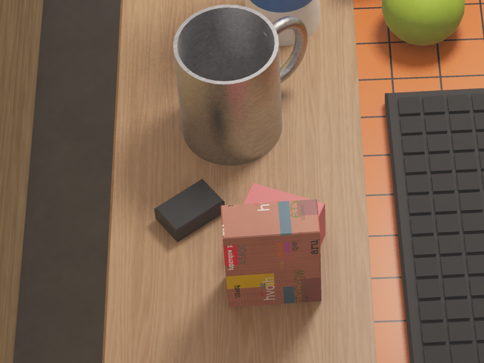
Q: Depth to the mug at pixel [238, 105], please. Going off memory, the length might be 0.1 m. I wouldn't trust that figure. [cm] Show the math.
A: Actual size ≈ 12.4 cm
Opposite edges: (216, 164), (247, 7)
Size in pixels = sqrt((247 - 216)^2 + (164 - 7)^2) = 160 px
Focal length ≈ 1990 px
Depth = focal length * actual size / size in pixels = 1990 * 12.4 / 160 = 154.2 cm
